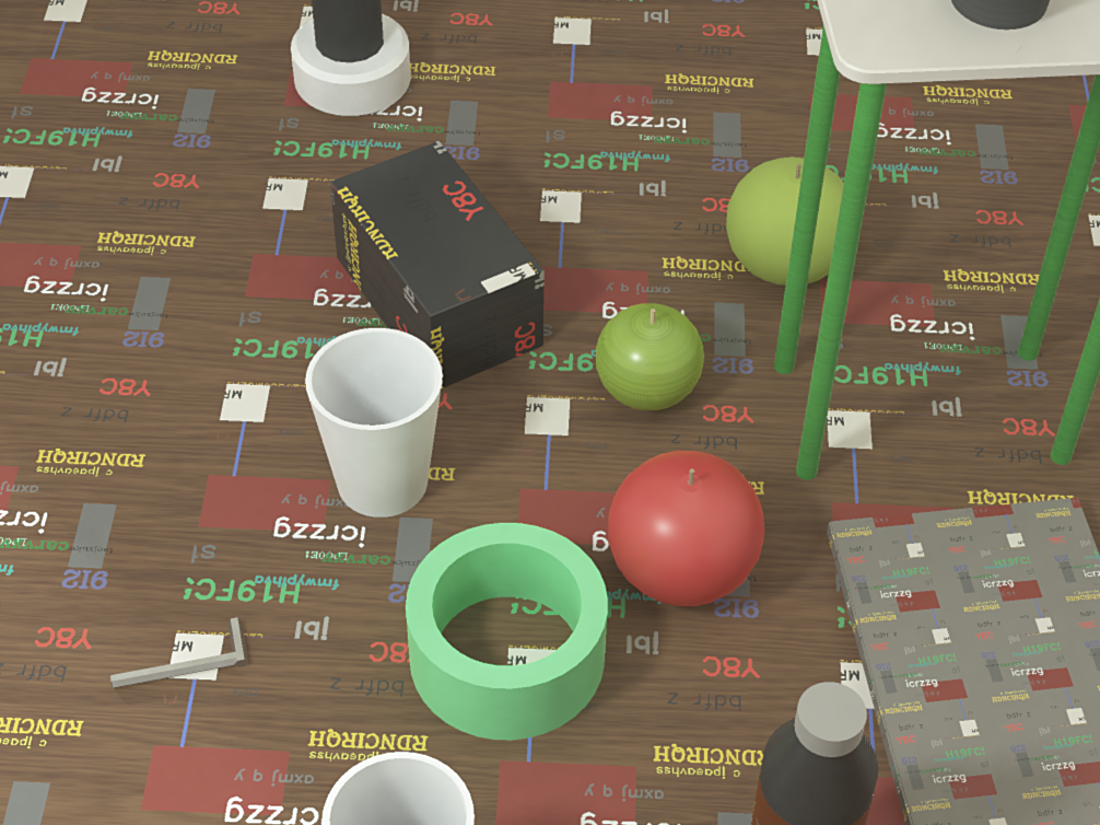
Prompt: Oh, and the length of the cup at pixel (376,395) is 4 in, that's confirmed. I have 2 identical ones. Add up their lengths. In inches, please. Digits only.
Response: 8

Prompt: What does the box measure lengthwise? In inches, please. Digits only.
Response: 5.7

